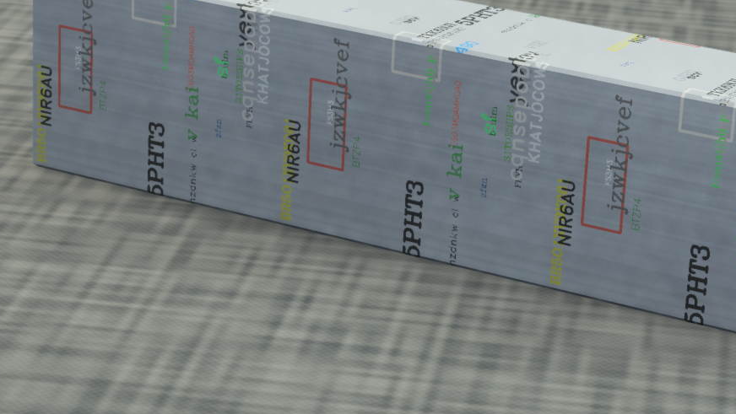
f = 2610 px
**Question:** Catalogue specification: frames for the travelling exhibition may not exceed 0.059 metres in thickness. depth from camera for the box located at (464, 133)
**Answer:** around 0.543 metres

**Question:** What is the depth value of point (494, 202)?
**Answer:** around 0.544 metres

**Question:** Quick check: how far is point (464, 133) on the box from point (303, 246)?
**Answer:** around 0.045 metres

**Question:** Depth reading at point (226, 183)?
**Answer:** around 0.577 metres

